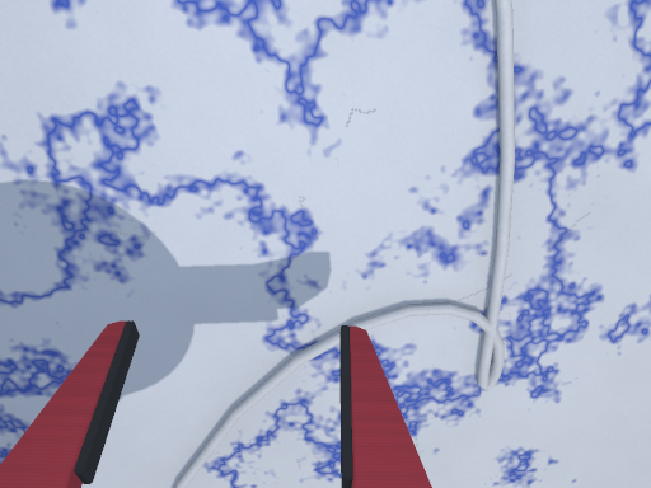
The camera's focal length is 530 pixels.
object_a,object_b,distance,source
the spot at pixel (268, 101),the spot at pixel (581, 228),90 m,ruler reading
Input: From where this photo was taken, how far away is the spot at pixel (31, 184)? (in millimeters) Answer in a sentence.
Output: The depth is 127 mm.
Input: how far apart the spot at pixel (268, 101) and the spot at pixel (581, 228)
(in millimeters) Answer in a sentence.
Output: About 90 mm, going by the photo. Is 90 m a typo?
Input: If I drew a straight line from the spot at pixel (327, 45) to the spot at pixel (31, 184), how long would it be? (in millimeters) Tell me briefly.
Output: ~79 mm
